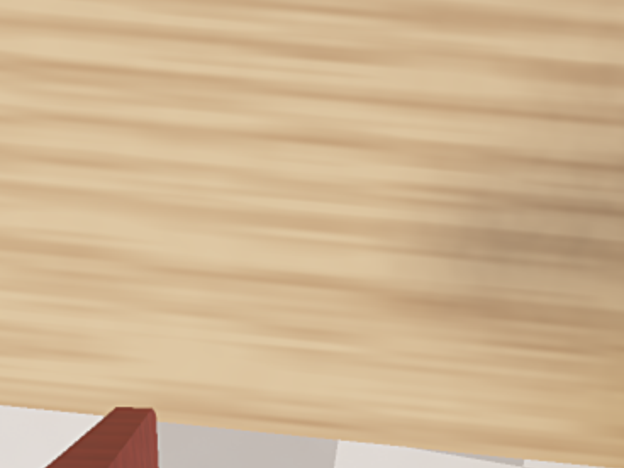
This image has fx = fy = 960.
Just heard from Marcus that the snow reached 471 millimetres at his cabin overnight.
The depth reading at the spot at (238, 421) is 220 millimetres.
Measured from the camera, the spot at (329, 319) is 211 millimetres away.
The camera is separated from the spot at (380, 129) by 199 millimetres.
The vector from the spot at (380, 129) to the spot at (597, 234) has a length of 51 millimetres.
